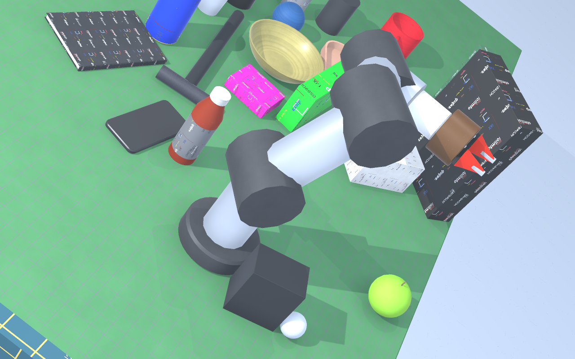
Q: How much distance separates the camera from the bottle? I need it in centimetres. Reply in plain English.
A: The camera is 133 centimeters from the bottle.
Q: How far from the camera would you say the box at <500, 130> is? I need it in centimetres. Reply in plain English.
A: Close to 151.7 centimeters.
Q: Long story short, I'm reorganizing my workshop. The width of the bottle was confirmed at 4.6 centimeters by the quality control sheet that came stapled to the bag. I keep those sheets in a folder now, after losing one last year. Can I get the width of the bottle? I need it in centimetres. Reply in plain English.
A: The answer is 4.6 centimeters.
